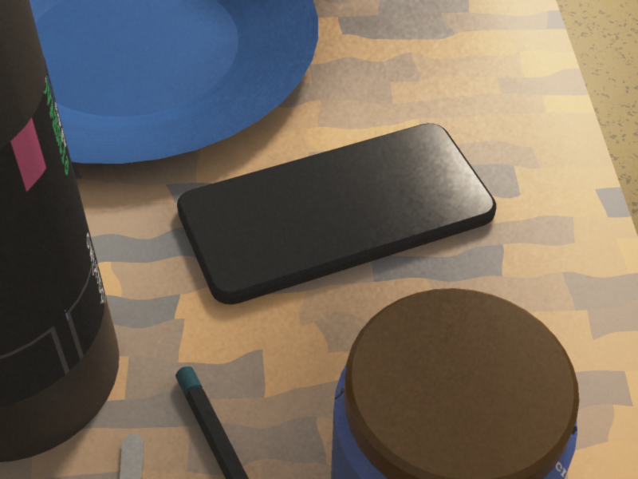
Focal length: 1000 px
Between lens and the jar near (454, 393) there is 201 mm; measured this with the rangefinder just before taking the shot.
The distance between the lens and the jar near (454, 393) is 201 mm.
